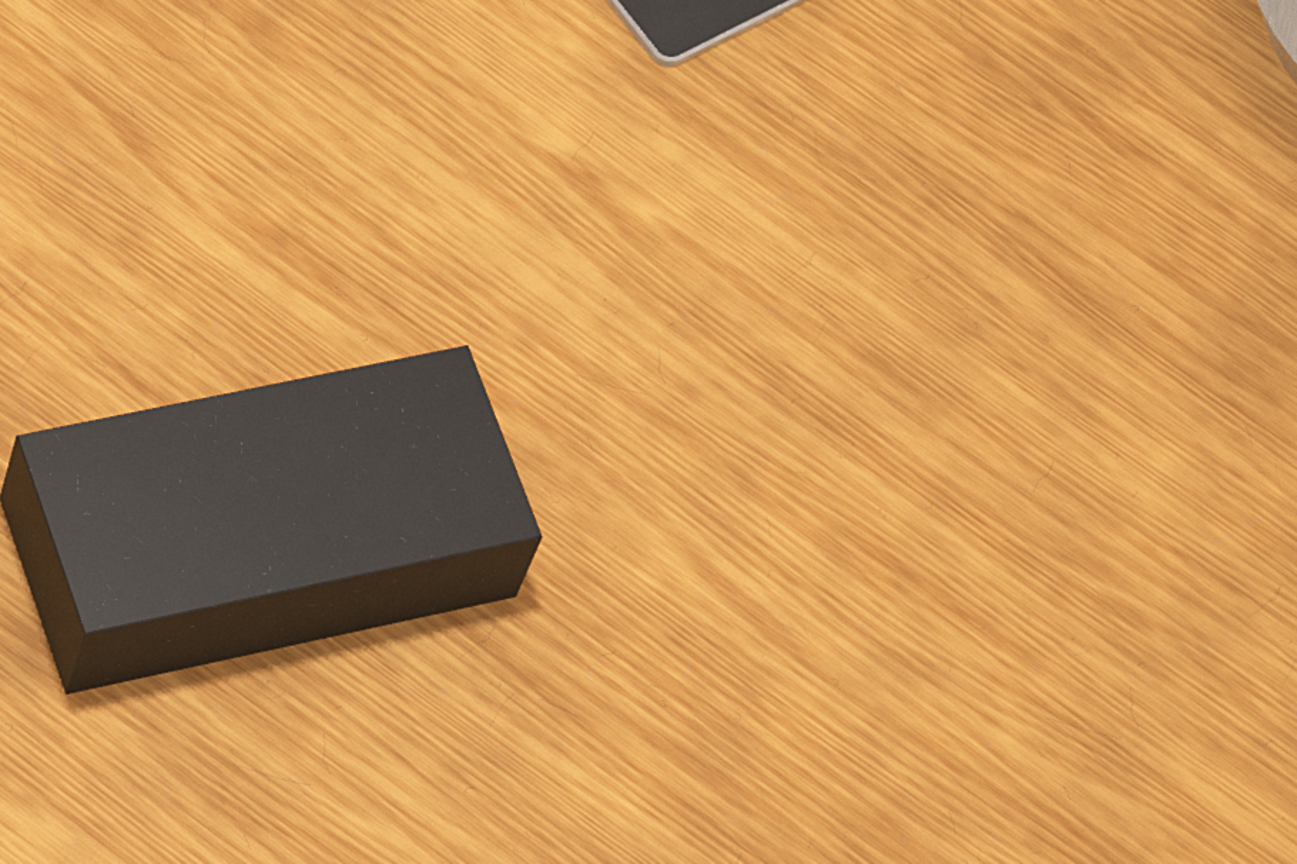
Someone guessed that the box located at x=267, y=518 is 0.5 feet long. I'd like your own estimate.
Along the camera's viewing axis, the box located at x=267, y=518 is 9.2 feet out.
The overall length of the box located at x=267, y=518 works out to 0.8 feet.
